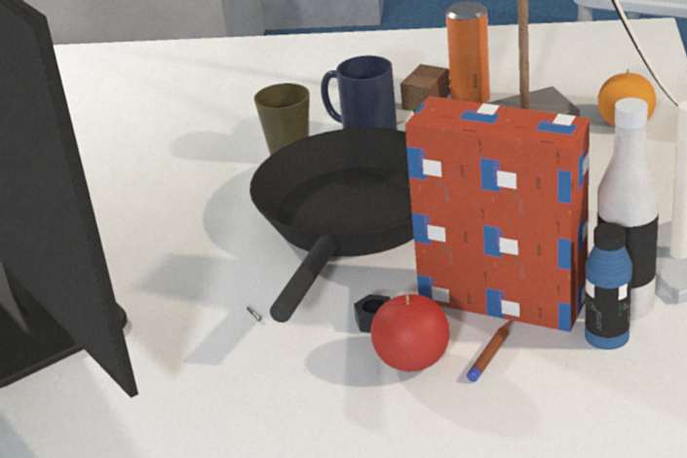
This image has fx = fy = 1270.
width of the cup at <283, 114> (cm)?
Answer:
~6 cm
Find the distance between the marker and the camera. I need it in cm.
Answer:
~124 cm
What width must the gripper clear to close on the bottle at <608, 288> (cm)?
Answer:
~4 cm
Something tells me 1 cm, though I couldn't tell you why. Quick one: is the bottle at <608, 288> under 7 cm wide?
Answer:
yes
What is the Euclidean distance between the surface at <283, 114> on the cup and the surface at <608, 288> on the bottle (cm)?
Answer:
~52 cm
